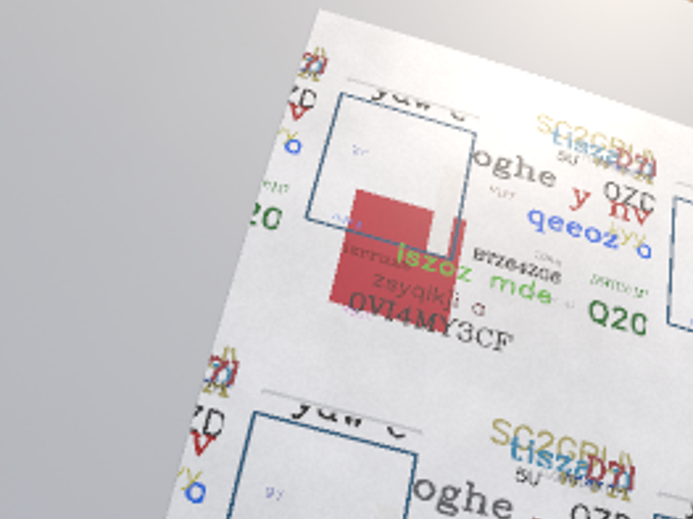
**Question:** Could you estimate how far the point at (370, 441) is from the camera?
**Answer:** 224 mm

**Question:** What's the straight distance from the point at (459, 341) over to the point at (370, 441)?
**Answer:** 31 mm

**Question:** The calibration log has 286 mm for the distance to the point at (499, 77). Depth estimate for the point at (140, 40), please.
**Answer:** 270 mm

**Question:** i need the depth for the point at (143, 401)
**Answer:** 222 mm

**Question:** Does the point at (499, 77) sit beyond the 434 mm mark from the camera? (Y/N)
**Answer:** N

